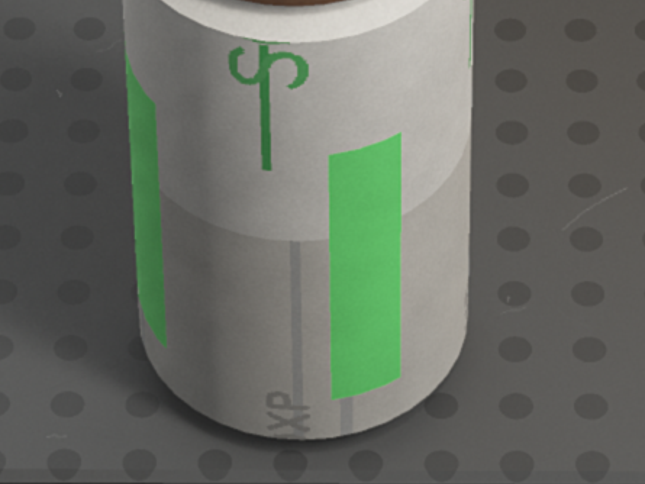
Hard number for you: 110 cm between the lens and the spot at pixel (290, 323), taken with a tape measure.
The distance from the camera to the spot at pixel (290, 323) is 110 cm.
